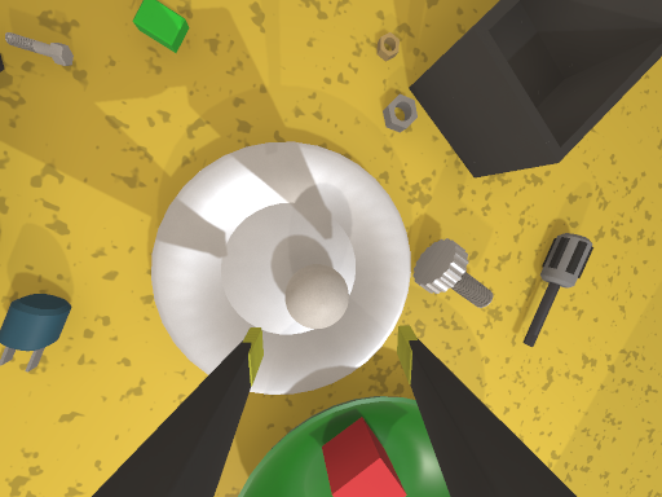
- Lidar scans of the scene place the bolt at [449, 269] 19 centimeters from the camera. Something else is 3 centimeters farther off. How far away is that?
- 22 centimeters.
